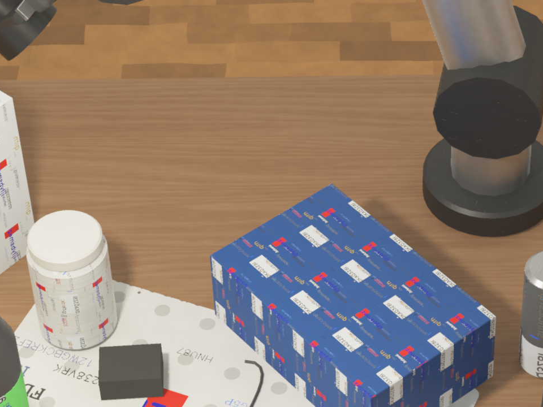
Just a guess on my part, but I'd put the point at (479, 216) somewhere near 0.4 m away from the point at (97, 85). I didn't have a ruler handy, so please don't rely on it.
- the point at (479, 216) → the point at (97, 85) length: 0.5 m
